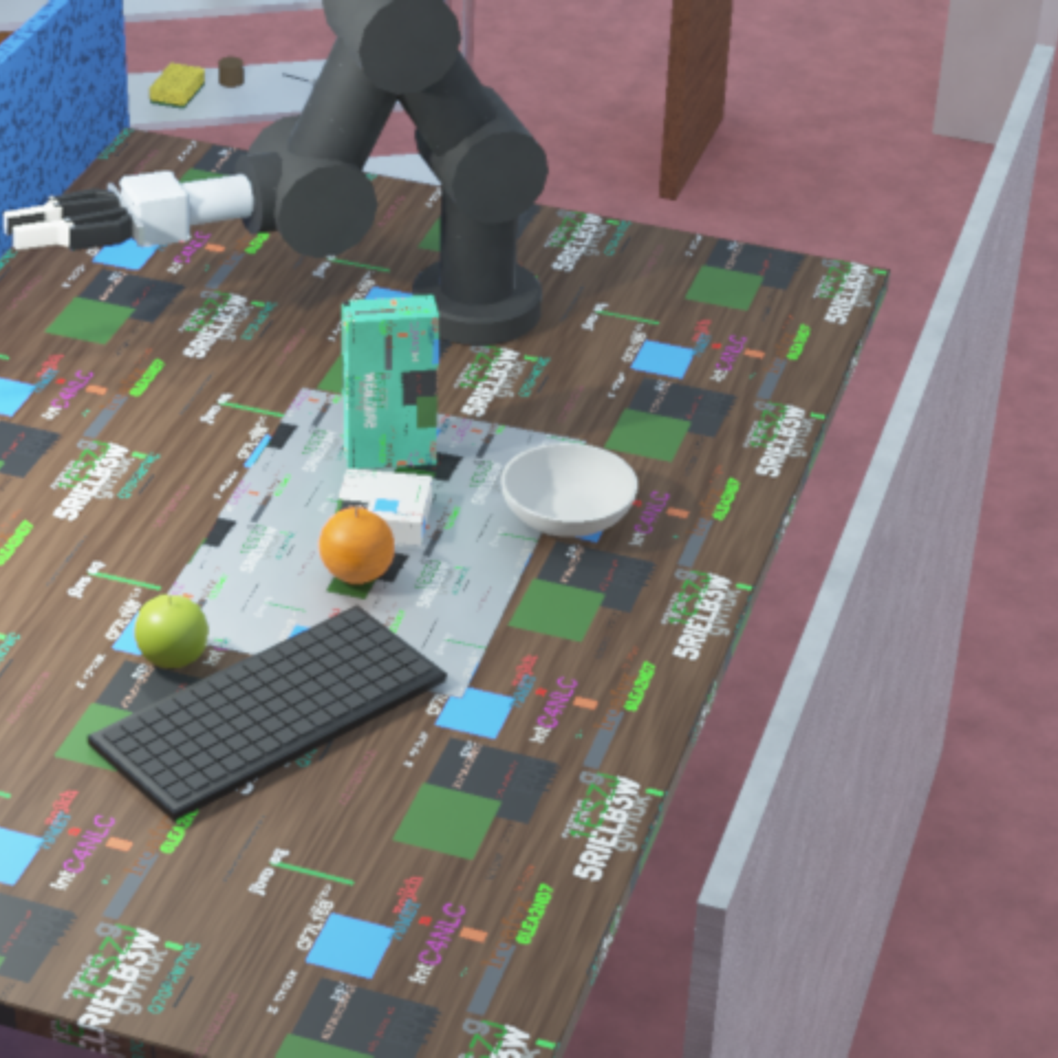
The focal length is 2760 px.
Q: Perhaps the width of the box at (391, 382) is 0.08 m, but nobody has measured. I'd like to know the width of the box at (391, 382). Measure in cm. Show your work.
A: Depth ~ 271.3 cm
Edge pixels: (344, 382), (437, 382)
Span in the image = 437 - 344 = 93 px
Real span = depth * span in the image / focal length = 271.3 * 93 / 2760 = 9.1 cm
